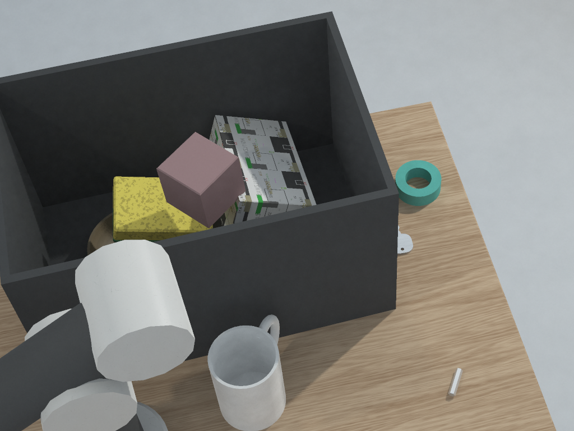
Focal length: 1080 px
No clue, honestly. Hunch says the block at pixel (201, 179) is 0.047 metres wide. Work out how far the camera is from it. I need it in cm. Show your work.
True span ≈ 8.1 cm
Edge pixels: (174, 151), (230, 207)
Span in the image = sqrt((230 - 174)^2 + (207 - 151)^2) = 79 px
Distance from the camera = focal length * true span / span in the image = 1080 * 8.1 / 79 = 110.7 cm
